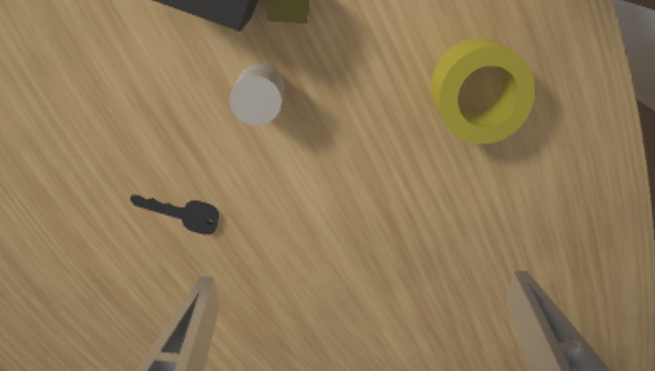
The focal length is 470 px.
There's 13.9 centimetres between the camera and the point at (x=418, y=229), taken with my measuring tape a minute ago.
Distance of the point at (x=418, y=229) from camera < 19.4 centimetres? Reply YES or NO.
YES
